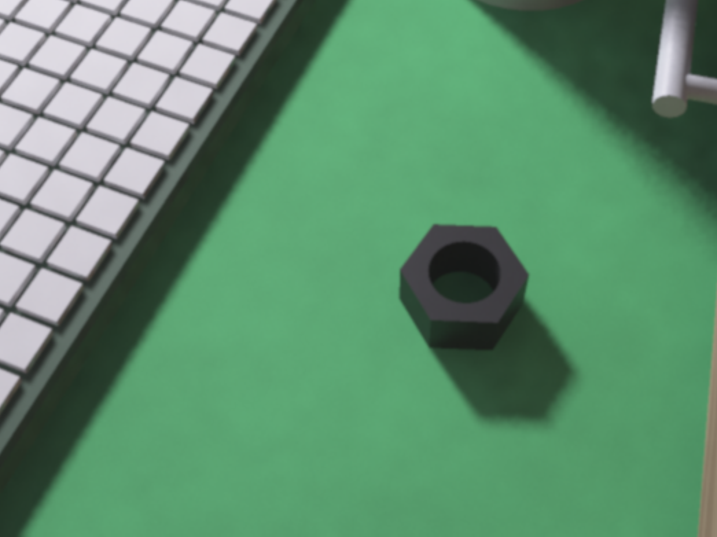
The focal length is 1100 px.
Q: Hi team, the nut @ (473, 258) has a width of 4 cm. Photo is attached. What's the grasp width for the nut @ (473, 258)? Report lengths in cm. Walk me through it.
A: Real span = 4.0 cm (your figure)
No estimate is needed, so the answer is 4.0 cm.
